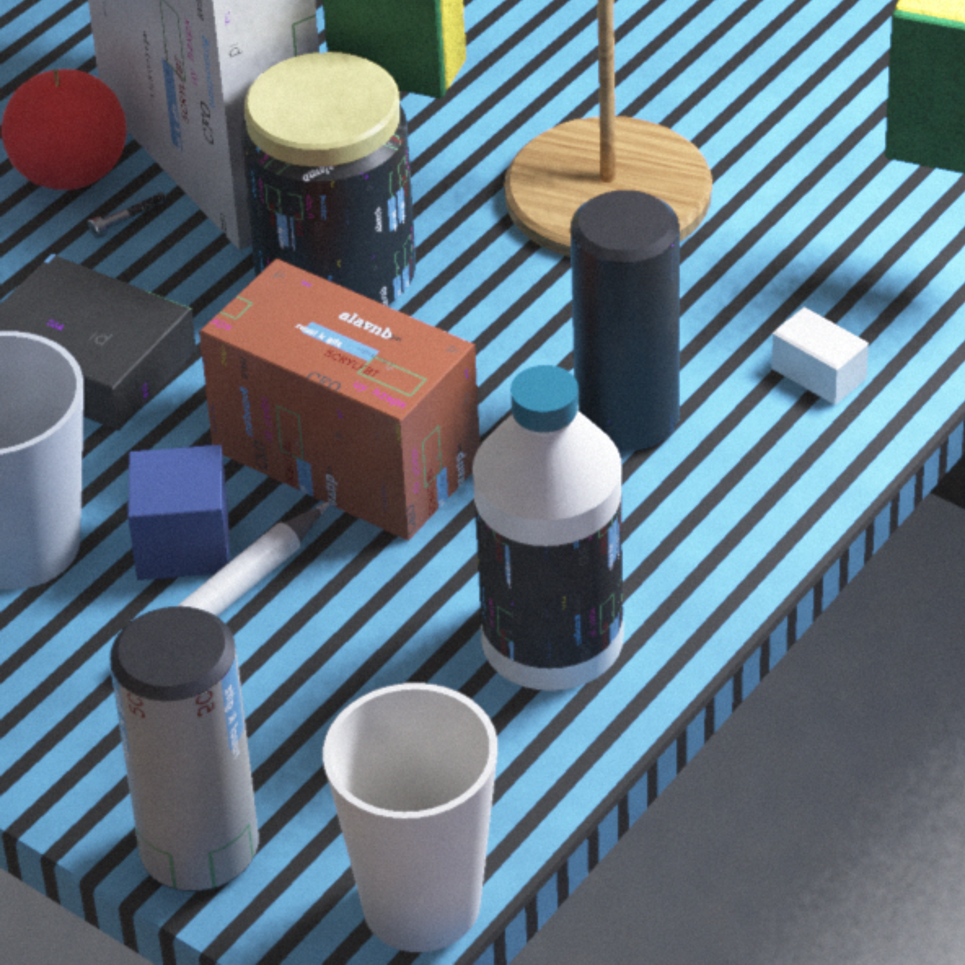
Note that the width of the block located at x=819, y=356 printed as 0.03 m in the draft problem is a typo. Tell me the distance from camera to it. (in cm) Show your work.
Real size ≈ 3.5 cm
Endpoints: (802, 385), (836, 326)
Size in the image = √((836 - 802)² + (385 - 326)²) = 68 px
Focal length ≈ 3430 px
Depth = focal length · real size / size in the image = 3430 · 3.5 / 68 = 176.5 cm
